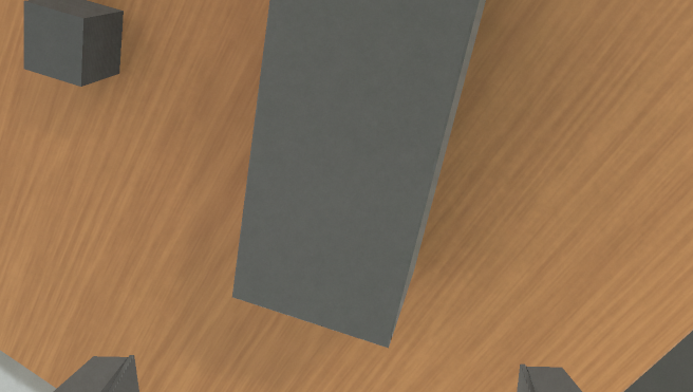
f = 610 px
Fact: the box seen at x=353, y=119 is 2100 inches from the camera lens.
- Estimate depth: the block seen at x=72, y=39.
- 10.2 inches.
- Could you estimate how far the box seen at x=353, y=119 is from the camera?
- Roughly 8 inches. The 2100 inches figure must have the wrong number or unit.
